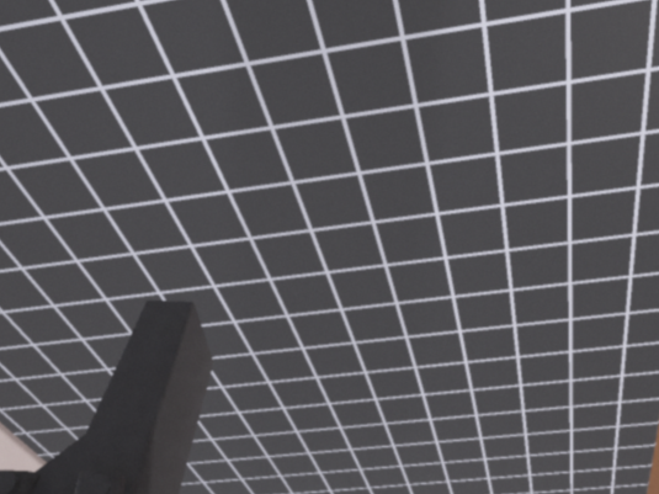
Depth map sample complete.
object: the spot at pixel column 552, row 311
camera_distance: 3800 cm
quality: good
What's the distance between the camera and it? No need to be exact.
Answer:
3800 cm can't be right. It looks like about 48 cm.
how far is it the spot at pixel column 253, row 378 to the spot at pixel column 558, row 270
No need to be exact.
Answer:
roughly 27 cm
